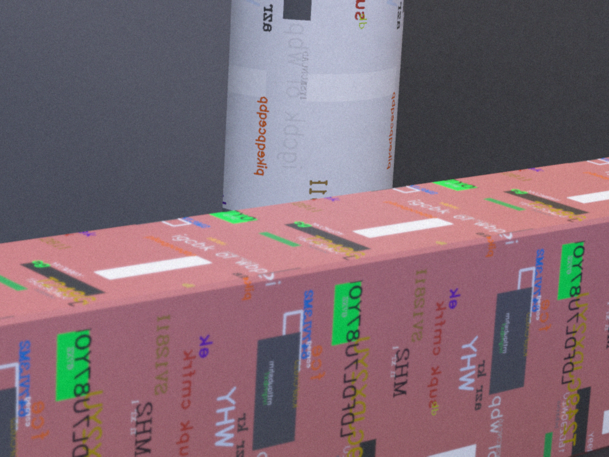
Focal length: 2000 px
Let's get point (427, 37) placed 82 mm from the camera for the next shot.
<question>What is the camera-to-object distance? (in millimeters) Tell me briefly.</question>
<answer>Somewhere near 841 mm.</answer>
